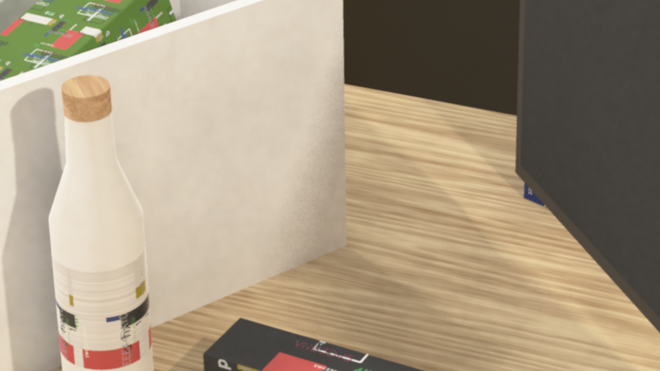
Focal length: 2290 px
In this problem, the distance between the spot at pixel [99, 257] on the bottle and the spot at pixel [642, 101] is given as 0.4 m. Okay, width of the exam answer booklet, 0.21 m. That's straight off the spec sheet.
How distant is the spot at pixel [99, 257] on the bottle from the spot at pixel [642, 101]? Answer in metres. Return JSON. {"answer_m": 0.4}
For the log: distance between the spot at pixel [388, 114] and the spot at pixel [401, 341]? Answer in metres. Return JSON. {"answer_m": 0.37}
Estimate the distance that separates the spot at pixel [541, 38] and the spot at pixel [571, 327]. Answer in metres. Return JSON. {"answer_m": 0.23}
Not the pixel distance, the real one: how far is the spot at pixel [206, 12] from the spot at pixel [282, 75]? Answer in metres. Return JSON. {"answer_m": 0.09}
